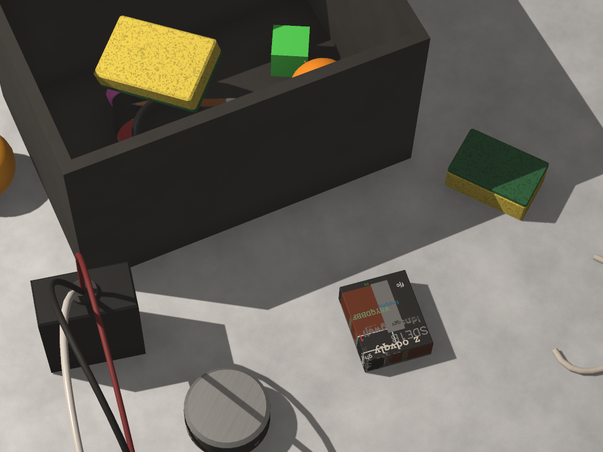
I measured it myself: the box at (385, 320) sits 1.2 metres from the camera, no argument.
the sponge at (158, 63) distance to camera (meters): 1.2
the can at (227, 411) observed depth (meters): 1.2
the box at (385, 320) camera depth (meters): 1.2
